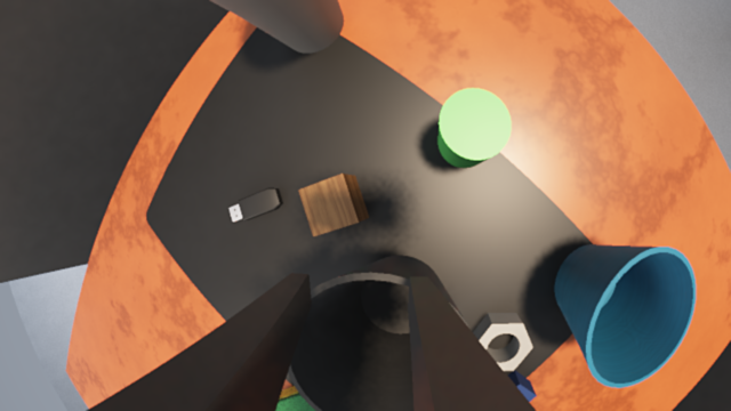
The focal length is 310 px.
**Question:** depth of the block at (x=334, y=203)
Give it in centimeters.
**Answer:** 19.1 cm

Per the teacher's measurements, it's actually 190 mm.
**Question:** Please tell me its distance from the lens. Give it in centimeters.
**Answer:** 19 cm

